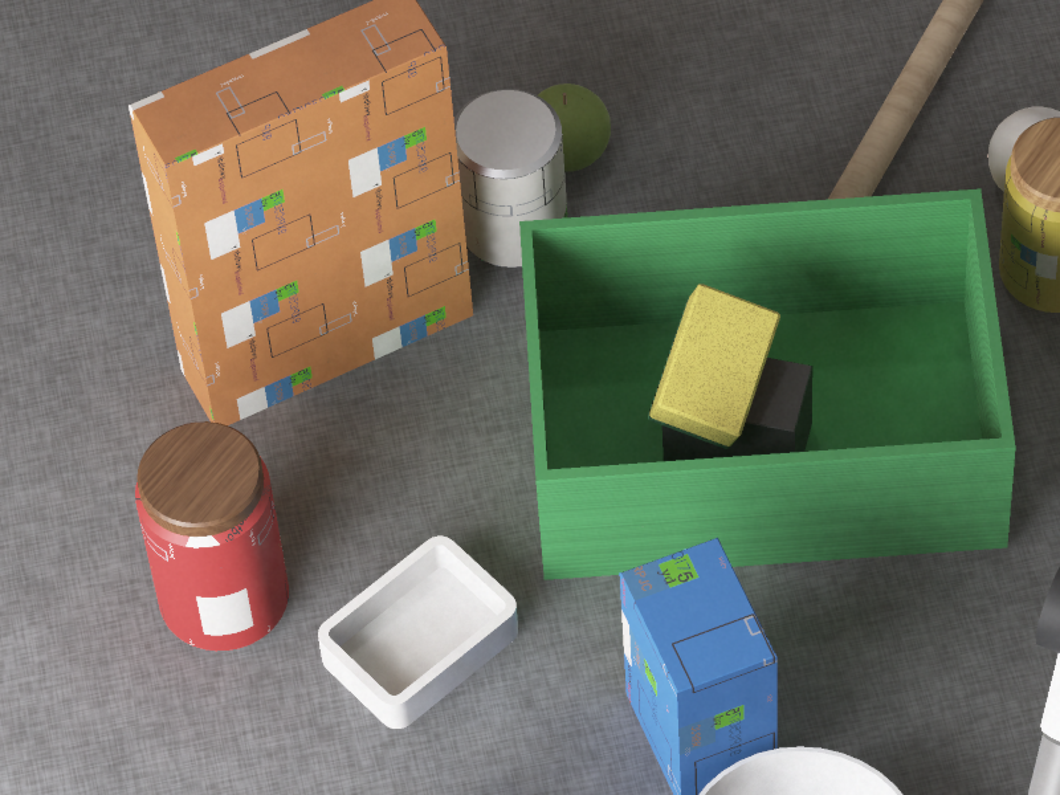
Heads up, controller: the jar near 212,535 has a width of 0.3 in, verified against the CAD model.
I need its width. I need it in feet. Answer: Roughly 0.3 ft. The 0.3 in figure must have the wrong number or unit.
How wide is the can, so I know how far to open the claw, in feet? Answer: 0.2 ft
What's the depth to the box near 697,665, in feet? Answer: 8.8 ft
